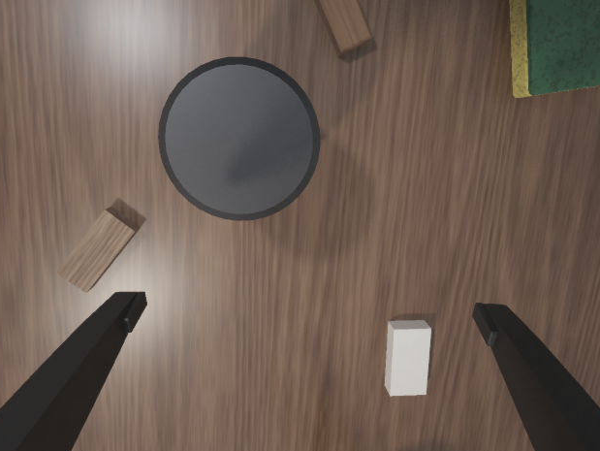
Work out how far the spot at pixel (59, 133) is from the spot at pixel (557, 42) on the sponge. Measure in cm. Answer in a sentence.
A string stretched from the spot at pixel (557, 42) on the sponge to the spot at pixel (59, 133) would measure 34 cm.
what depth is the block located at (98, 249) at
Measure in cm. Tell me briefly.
The block located at (98, 249) sits 29 cm from the camera.
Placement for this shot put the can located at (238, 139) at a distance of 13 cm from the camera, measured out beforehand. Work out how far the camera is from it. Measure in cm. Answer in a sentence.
The distance between the lens and the can located at (238, 139) is 13 cm.
